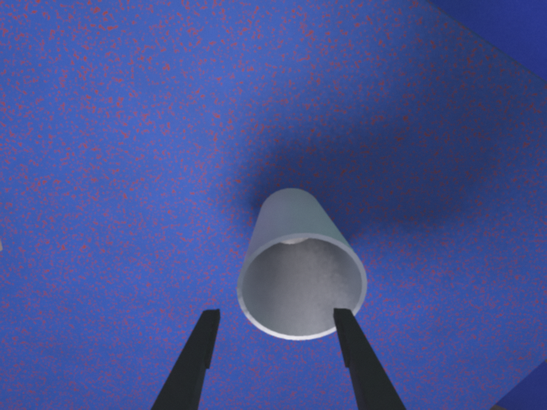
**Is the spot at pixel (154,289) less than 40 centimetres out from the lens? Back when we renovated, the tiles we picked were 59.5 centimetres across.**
yes

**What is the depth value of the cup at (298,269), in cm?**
It's 27.1 centimetres away.

